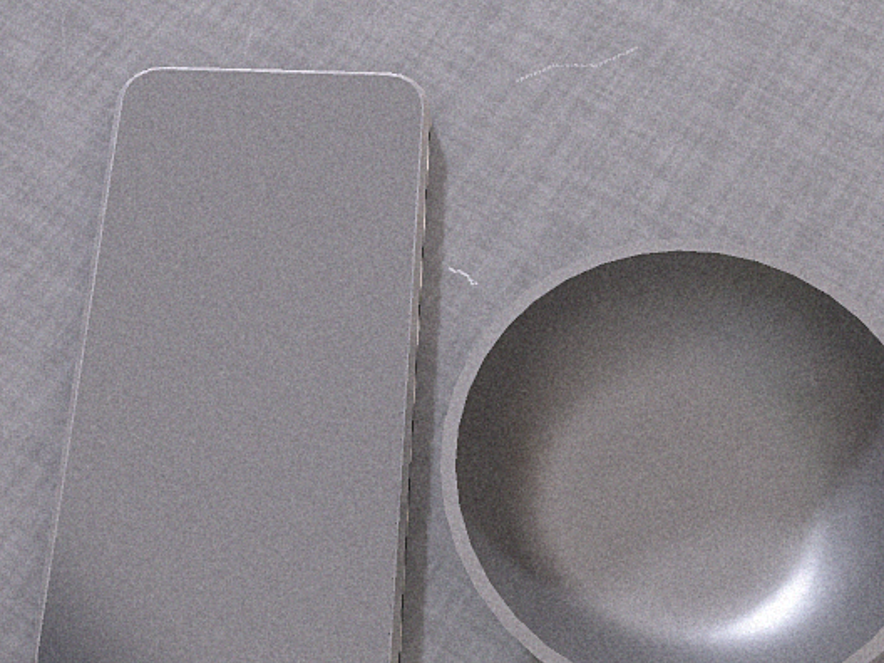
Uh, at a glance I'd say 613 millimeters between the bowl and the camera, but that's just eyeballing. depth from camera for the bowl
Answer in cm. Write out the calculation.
True span ~ 10.1 cm
Edges: (517, 300), (875, 657)
Span in pixels = sqrt((875 - 517)**2 + (657 - 300)**2) = 506 px
Focal length ~ 1520 px
Depth = focal length * true span / span in pixels = 1520 * 10.1 / 506 = 30.3 cm
